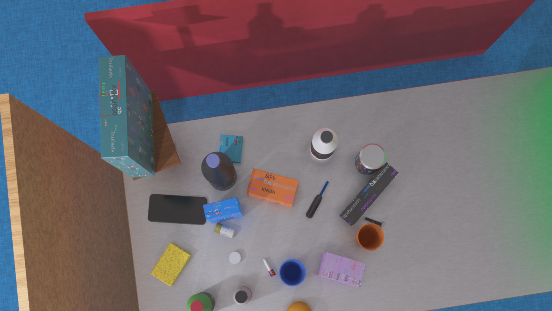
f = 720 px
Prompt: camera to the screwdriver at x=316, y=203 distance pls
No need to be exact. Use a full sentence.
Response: In camera coordinates, the screwdriver at x=316, y=203 has a depth of 188 cm.

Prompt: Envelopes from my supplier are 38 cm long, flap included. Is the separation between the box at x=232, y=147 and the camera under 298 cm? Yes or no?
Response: yes

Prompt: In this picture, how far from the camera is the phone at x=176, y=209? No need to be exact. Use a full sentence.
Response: The phone at x=176, y=209 has a depth from the camera of 189 cm.

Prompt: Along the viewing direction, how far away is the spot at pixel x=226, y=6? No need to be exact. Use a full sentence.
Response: Along the camera's viewing axis, the spot at pixel x=226, y=6 is 183 cm out.

